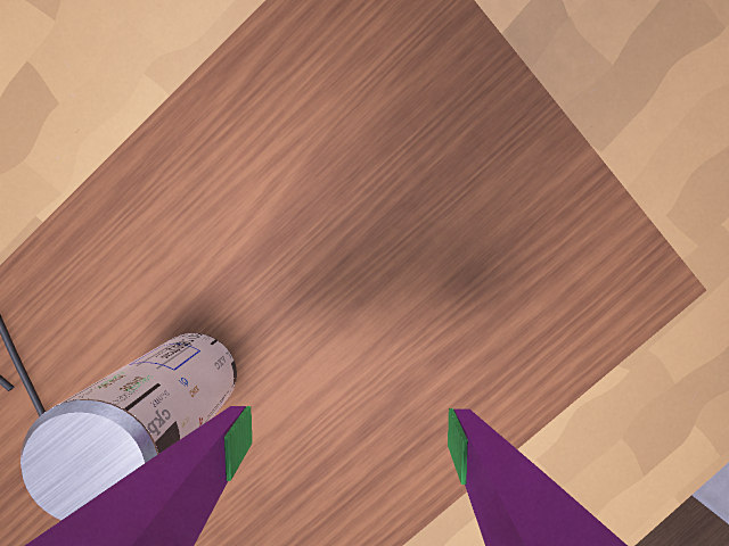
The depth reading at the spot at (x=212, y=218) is 28 centimetres.
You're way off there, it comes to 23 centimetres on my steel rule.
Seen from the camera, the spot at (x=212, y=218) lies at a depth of 23 centimetres.
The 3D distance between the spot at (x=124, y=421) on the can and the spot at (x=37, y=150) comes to 19 centimetres.
